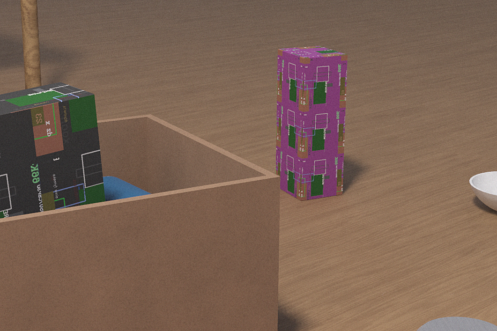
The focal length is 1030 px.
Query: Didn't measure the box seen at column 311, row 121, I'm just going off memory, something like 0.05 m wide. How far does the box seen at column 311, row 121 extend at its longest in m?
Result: close to 0.2 m
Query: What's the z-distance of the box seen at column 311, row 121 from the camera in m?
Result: The box seen at column 311, row 121 sits about 1.34 m away.
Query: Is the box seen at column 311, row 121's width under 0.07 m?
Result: no
